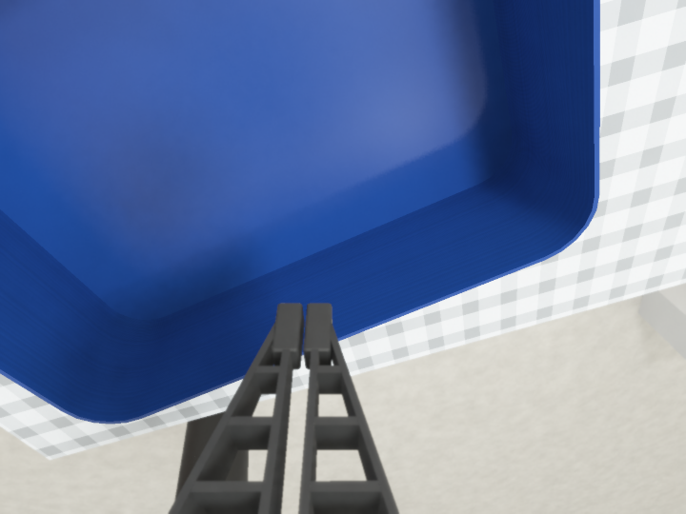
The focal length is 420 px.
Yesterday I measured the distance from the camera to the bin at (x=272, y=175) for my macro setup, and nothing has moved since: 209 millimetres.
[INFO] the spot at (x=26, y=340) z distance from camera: 184 millimetres
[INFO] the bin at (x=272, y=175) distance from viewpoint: 209 millimetres
